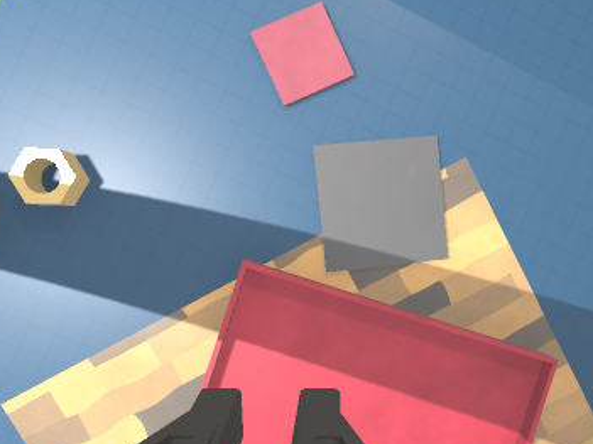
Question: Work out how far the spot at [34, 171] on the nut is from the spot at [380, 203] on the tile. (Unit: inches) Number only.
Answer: 10.1

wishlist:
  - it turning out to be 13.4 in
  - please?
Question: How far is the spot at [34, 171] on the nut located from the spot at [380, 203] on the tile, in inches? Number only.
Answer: 10.1

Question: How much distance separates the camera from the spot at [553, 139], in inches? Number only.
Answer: 13.4

